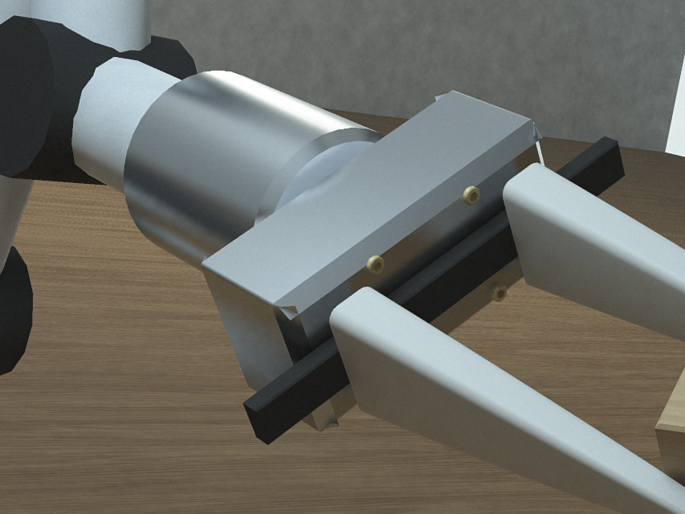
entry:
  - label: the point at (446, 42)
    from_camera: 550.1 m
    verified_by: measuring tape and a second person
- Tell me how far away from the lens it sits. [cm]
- About 550.1cm, going by the photo. Is 550.1 m a typo?
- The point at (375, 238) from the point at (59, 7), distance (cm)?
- About 18.1cm.
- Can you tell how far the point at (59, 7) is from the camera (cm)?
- About 57.9cm.
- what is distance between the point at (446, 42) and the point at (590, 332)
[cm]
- About 357.2cm.
